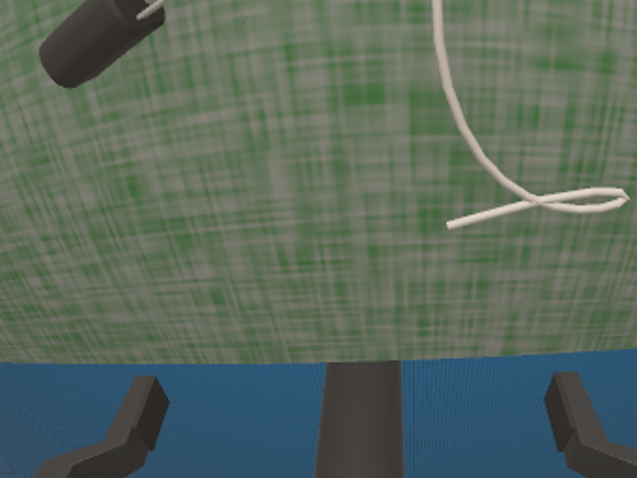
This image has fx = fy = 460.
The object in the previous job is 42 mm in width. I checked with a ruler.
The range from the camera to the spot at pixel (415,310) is 220 mm.
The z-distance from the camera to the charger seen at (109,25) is 129 mm.
